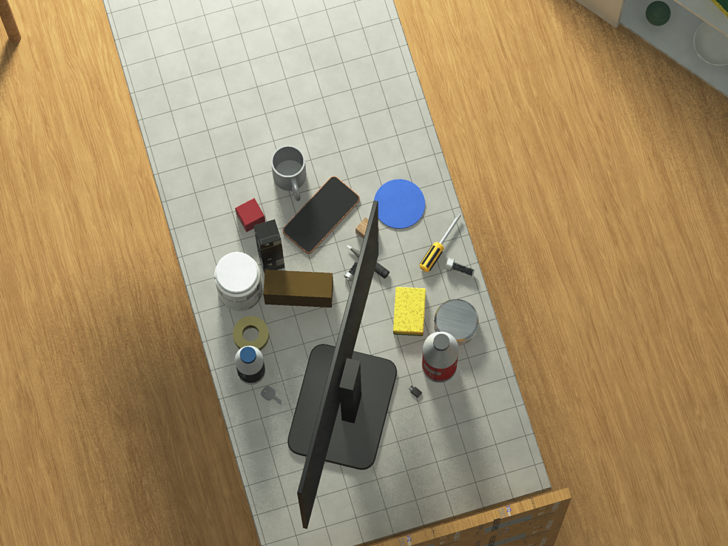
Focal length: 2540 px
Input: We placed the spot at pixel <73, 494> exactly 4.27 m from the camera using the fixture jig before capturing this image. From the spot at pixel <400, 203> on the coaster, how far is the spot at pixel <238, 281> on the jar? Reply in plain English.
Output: I get 0.3 m.
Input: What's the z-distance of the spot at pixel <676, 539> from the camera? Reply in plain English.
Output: Depth: 4.24 m.
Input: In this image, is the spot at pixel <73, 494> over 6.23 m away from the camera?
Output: No.
